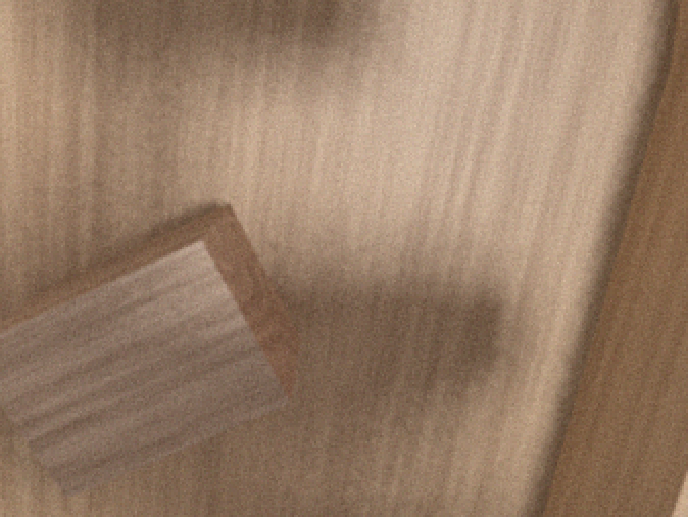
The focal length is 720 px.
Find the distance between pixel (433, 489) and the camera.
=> roughly 19.4 cm
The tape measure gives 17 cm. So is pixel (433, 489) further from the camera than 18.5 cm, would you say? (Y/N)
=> N
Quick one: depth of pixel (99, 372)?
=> roughly 12.8 cm
